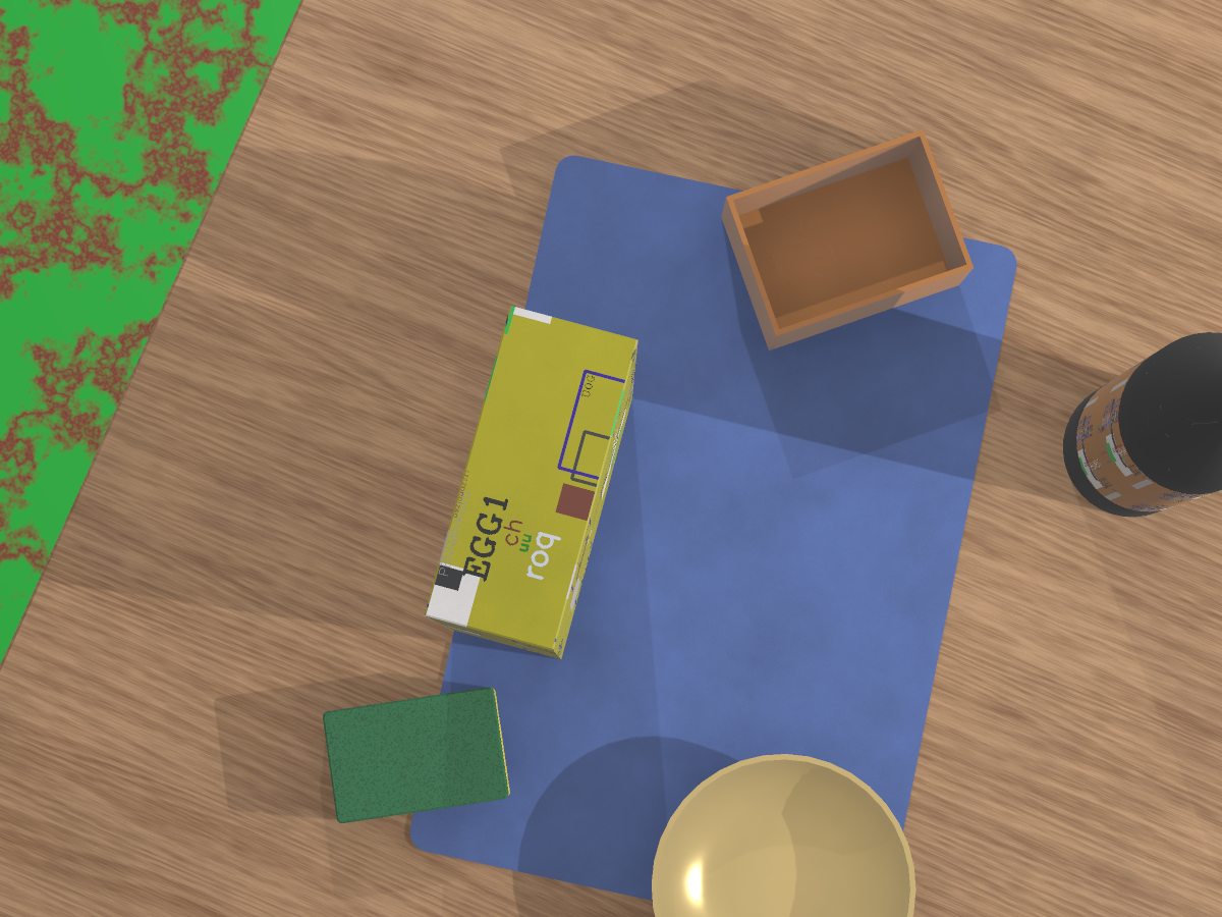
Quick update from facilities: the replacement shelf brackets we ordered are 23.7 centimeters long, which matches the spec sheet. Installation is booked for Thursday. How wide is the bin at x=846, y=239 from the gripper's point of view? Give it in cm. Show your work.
Depth ~ 135.7 cm
Edge pixels: (742, 275), (949, 204)
Size in the image = sqrt((949 - 742)**2 + (275 - 204)**2) = 219 px
Focal length ~ 2500 px
Real size = depth * size in the image / focal length = 135.7 * 219 / 2500 = 11.9 cm
